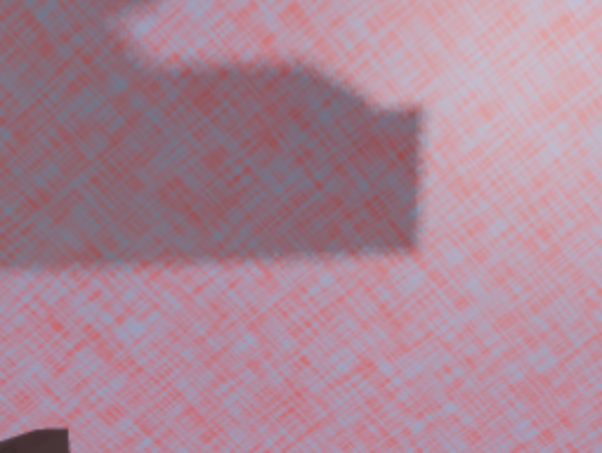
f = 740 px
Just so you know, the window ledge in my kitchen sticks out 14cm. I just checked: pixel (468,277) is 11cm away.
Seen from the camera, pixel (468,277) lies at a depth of 11cm.
